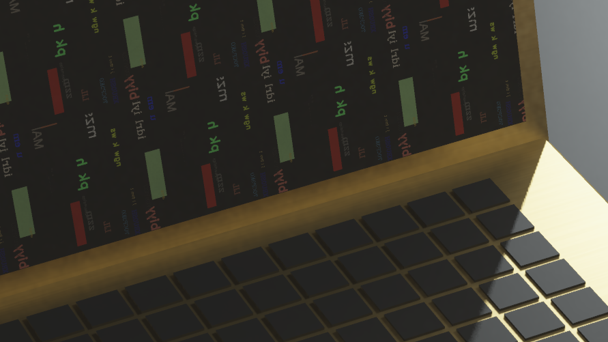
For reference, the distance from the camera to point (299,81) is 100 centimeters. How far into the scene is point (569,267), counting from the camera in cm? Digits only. 98.3
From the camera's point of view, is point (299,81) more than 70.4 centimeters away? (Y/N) Y
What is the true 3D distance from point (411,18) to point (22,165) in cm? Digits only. 14.2
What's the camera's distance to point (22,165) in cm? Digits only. 96.8
